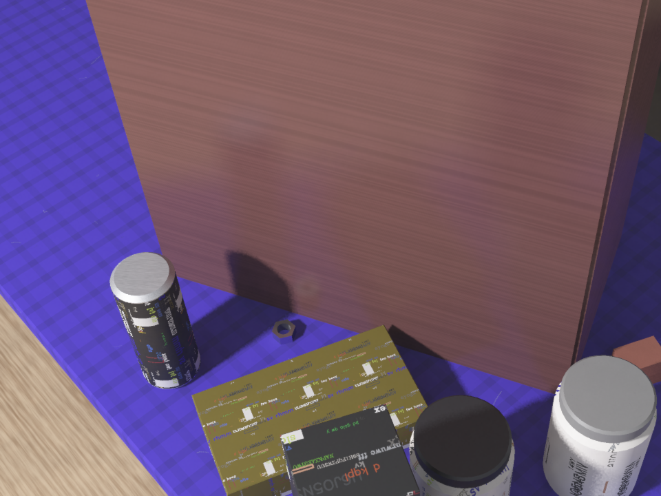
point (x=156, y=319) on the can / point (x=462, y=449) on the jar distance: 27 centimeters
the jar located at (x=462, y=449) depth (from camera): 74 centimeters
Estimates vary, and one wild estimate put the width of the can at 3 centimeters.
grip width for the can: 5 centimeters
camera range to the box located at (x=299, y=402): 85 centimeters
